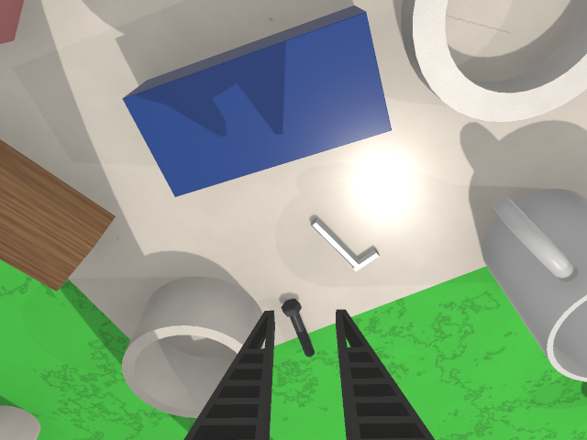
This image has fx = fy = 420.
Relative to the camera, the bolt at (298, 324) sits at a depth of 12.1 inches.
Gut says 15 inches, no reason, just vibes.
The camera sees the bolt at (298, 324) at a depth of 12.1 inches.
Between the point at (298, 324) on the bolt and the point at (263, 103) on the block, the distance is 6.9 inches.
